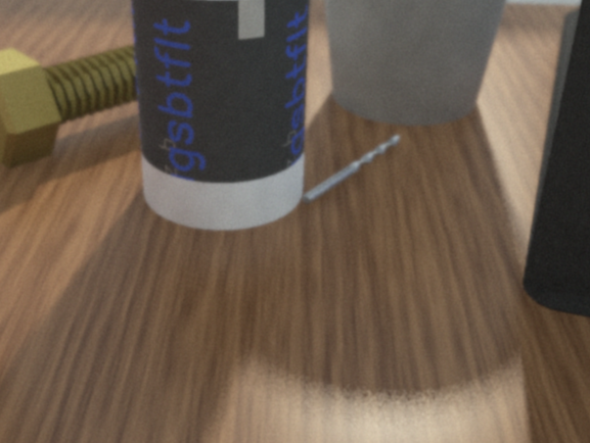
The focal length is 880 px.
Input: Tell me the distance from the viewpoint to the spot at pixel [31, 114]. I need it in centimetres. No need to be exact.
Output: 27
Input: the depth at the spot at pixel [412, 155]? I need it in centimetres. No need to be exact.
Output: 29
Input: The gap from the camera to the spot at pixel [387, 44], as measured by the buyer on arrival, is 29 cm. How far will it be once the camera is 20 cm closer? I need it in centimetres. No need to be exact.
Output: 9
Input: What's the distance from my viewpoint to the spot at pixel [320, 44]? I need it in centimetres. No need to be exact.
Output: 37
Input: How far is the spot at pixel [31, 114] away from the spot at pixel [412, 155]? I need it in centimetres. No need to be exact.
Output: 12
